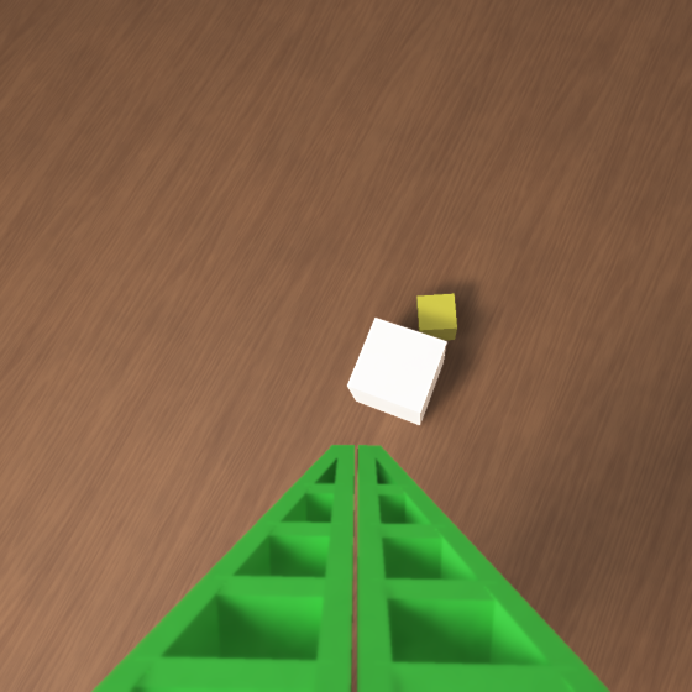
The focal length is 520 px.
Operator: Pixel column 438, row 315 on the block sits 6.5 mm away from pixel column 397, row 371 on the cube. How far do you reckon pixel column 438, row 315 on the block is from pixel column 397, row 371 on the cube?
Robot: It looks closer to 6.5 cm, so I'd double-check that 6.5 mm.
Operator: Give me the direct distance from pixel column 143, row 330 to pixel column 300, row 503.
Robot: The distance is about 42.1 cm.
